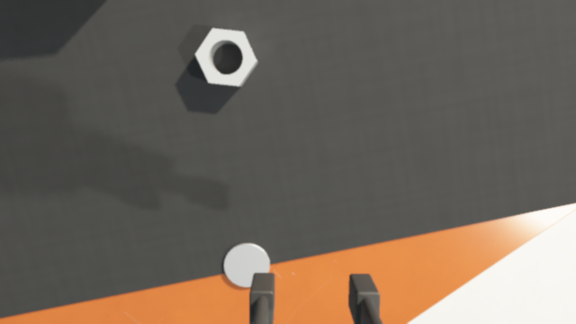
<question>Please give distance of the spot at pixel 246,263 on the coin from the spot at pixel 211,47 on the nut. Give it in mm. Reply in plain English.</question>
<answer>About 116 mm.</answer>
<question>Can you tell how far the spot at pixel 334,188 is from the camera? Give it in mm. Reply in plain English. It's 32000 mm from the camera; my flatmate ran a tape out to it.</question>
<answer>32000 mm can't be right. It looks like about 221 mm.</answer>
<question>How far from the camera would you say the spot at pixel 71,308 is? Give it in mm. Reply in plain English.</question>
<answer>Roughly 229 mm from the viewpoint.</answer>
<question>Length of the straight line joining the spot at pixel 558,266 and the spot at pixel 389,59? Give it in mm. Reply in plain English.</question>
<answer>Straight line: 1183 mm.</answer>
